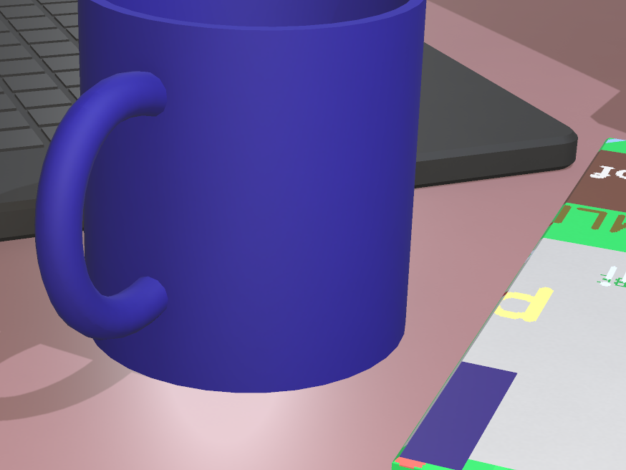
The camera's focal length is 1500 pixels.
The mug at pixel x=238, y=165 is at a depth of 13.2 inches.
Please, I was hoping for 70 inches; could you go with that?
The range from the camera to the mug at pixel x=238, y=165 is 13.2 inches.
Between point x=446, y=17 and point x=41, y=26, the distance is 7.5 inches.
